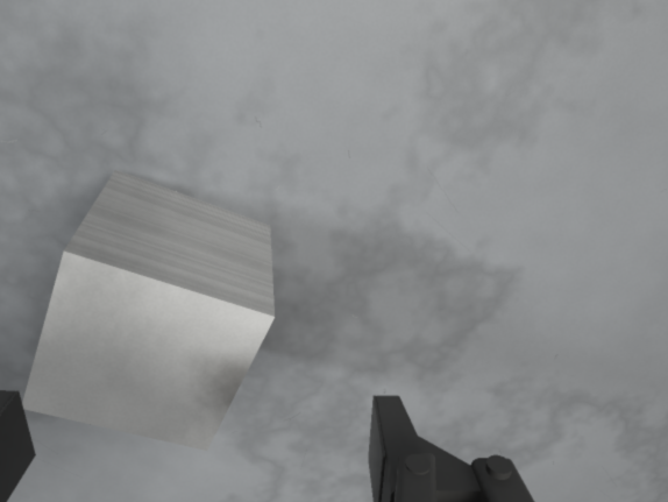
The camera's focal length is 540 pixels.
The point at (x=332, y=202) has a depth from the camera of 19.3 cm.
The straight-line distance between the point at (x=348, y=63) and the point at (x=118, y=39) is 7 cm.
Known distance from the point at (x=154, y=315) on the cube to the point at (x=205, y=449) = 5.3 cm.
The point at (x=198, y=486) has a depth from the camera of 25.7 cm.
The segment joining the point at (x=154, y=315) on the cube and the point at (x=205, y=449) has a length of 5.3 cm.
